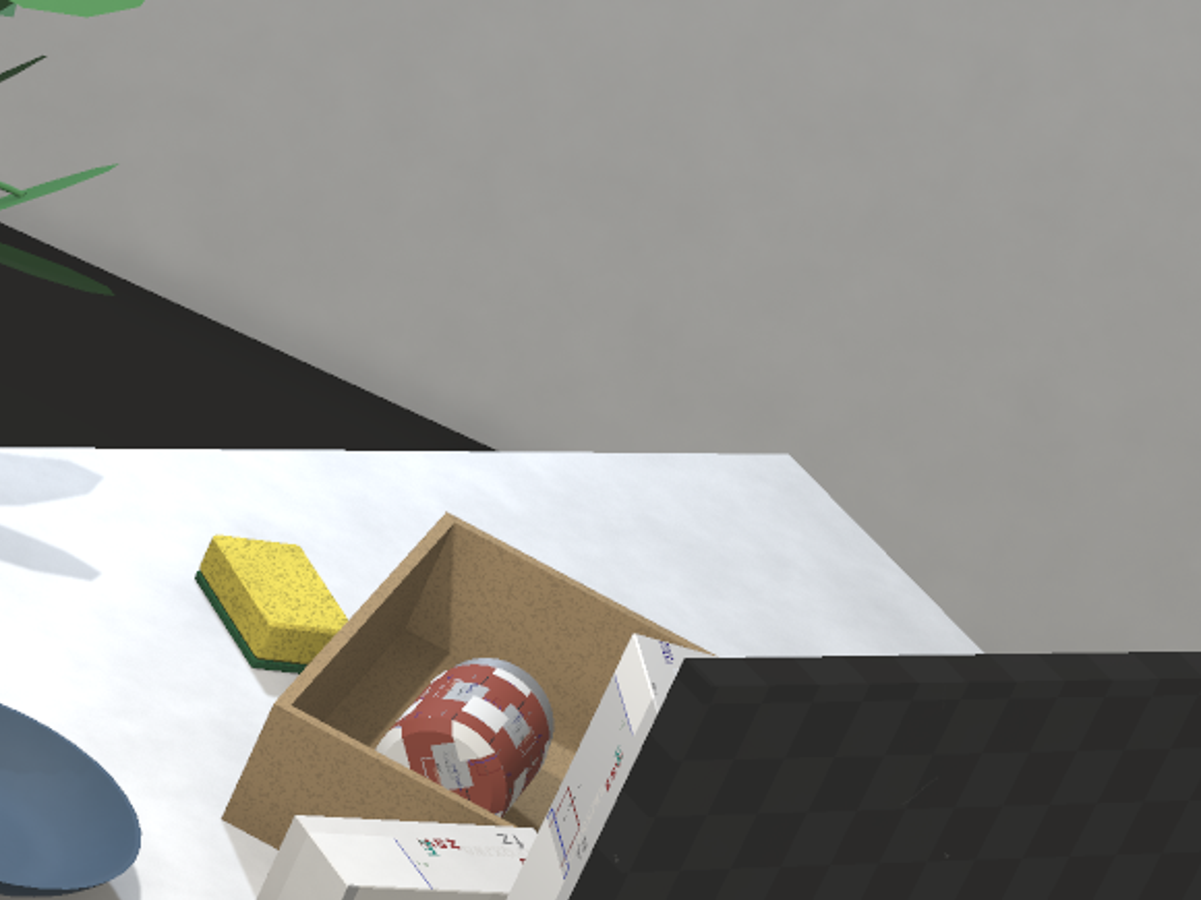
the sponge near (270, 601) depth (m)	4.75
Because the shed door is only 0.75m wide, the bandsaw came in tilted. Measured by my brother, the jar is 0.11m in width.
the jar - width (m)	0.11
